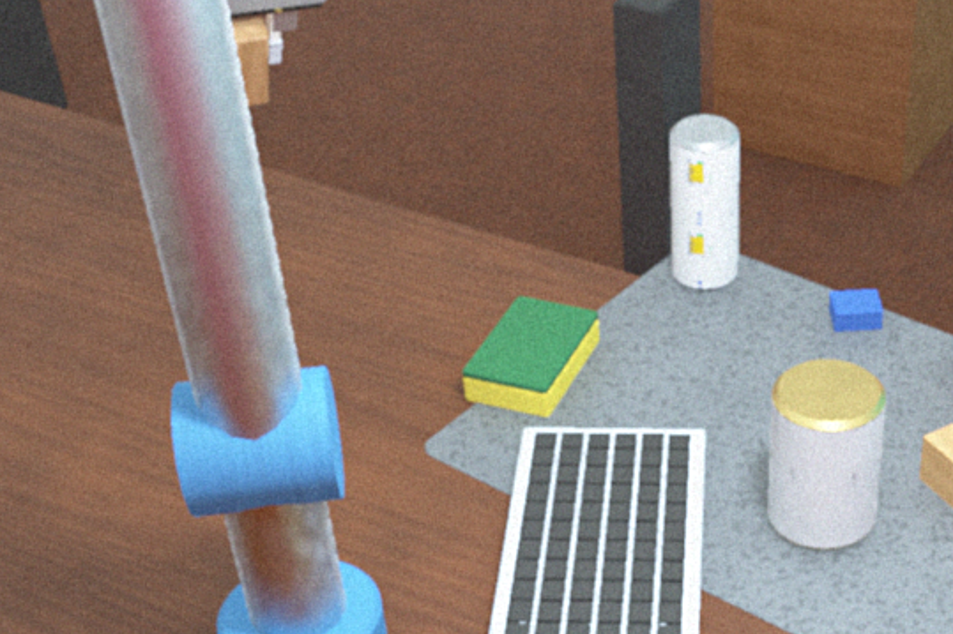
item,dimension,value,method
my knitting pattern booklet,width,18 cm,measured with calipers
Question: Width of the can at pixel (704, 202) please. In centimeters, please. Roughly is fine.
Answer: About 5 cm.

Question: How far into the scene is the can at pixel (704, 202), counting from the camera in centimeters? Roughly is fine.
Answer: About 130 cm.

